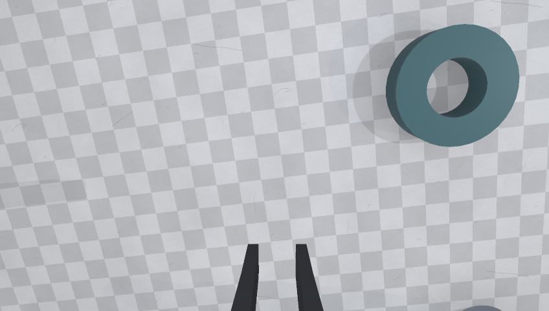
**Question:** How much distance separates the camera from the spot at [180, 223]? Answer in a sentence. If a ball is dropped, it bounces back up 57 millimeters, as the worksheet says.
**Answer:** Along the camera's viewing axis, the spot at [180, 223] is 223 millimeters out.

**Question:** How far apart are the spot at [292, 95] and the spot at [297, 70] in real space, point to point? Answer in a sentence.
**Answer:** In the real scene, the spot at [292, 95] and the spot at [297, 70] are separated by 15 millimeters, point to point.

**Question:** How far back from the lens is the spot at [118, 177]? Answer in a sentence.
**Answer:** Measured from the camera, the spot at [118, 177] is 217 millimeters away.

